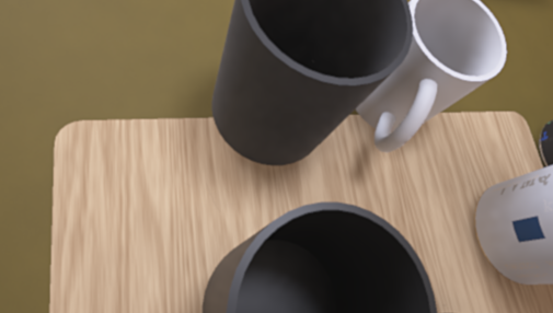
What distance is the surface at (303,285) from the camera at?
I'd say 22.9 cm.

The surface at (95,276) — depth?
The surface at (95,276) sits about 20.7 cm away.

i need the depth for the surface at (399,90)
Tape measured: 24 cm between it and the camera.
The depth is 24 cm.

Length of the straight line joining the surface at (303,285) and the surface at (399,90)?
Straight line: 13.2 cm.

